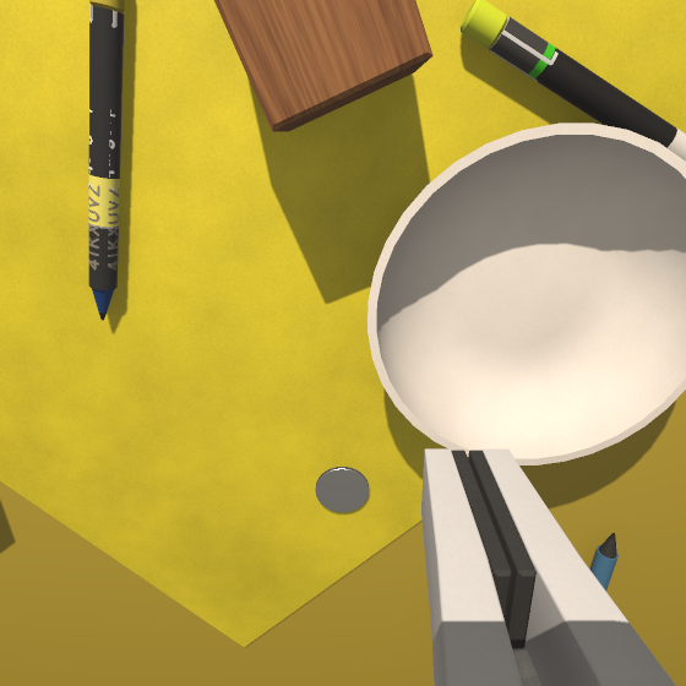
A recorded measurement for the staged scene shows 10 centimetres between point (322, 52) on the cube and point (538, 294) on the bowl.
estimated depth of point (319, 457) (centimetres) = 19.6
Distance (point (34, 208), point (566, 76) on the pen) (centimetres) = 16.1
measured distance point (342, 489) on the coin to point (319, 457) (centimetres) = 1.6
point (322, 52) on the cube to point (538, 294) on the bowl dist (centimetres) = 10
